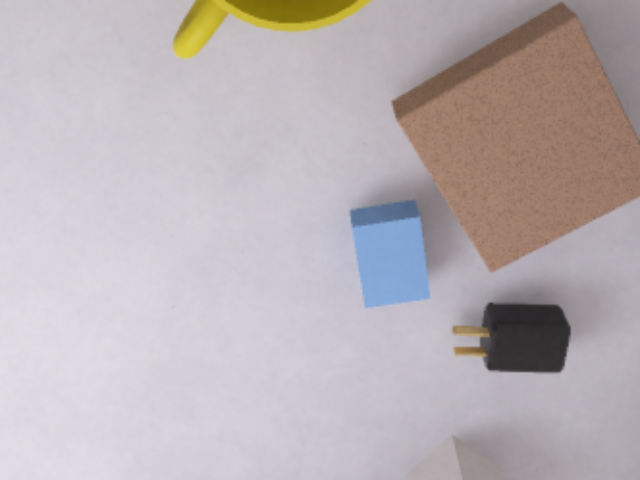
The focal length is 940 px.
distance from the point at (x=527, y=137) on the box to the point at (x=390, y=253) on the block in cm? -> A string stretched from the point at (x=527, y=137) on the box to the point at (x=390, y=253) on the block would measure 8.9 cm.
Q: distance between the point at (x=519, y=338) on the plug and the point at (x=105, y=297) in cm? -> A string stretched from the point at (x=519, y=338) on the plug to the point at (x=105, y=297) would measure 22.3 cm.
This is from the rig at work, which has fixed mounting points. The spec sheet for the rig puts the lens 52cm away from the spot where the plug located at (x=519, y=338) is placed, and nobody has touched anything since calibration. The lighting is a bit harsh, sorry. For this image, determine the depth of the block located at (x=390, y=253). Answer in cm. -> The distance from the camera to the block located at (x=390, y=253) is 50.2 cm.
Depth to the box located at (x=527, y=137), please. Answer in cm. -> The box located at (x=527, y=137) has a depth from the camera of 46.5 cm.
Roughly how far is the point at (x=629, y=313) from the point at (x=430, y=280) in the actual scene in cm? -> Measured in 3D, the distance from the point at (x=629, y=313) to the point at (x=430, y=280) is 11.7 cm.
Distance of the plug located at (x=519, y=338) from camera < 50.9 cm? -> no
